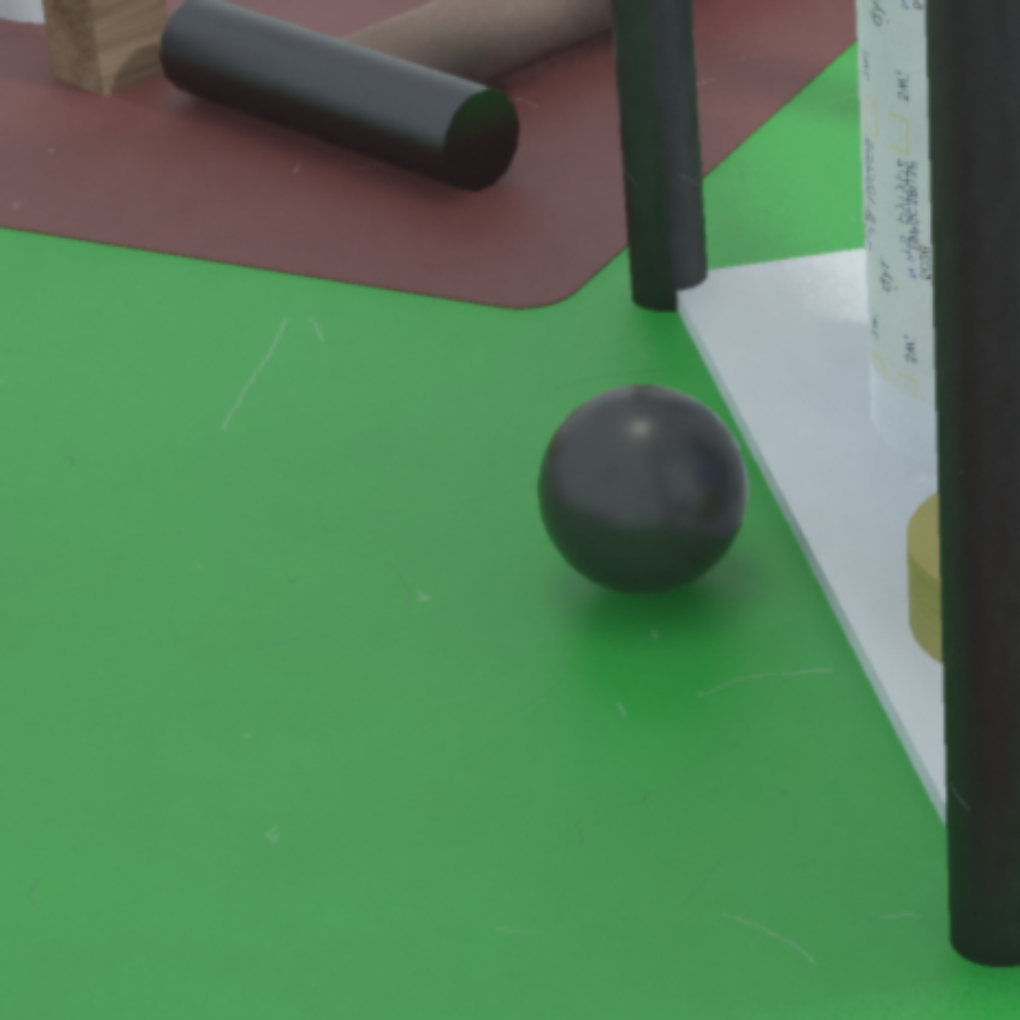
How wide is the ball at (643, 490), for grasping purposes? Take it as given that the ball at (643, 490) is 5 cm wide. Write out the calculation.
Real size ≈ 5.0 cm (your figure)
No estimate is needed, so the answer is 5.0 cm.
